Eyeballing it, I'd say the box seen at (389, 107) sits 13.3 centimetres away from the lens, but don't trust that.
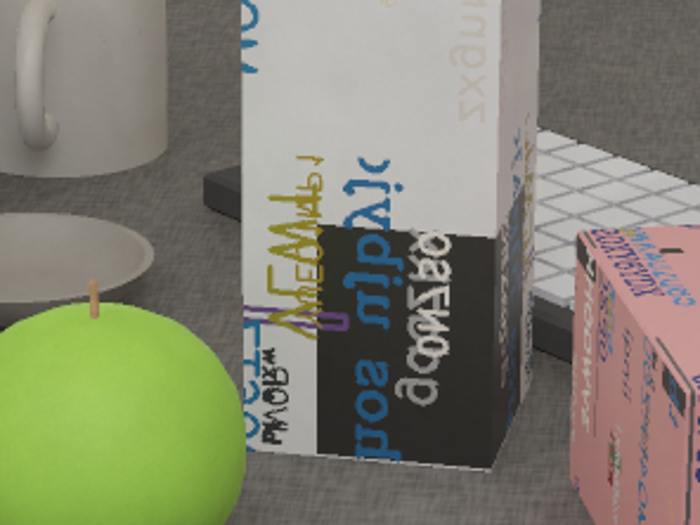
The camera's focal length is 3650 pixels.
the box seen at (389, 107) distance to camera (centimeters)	104
